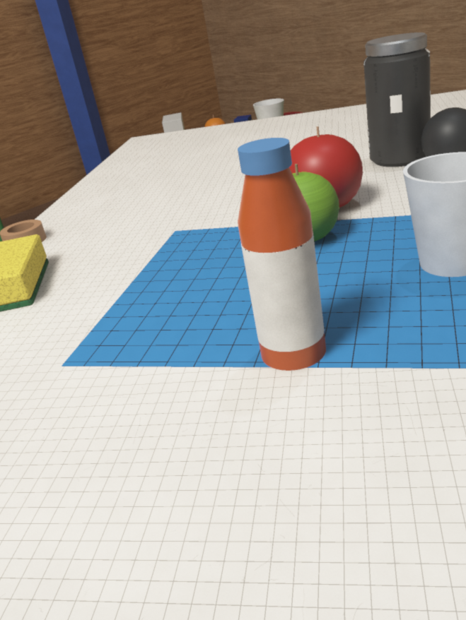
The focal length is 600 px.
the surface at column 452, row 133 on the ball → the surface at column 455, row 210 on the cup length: 25.7 cm.
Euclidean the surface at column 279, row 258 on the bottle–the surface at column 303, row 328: 5.1 cm.
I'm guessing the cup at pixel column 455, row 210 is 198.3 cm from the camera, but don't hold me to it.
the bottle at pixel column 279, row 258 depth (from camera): 35.1 cm.
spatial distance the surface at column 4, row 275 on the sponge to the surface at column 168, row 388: 22.9 cm.
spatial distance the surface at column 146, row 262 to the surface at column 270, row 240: 27.2 cm.
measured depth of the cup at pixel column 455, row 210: 42.7 cm.
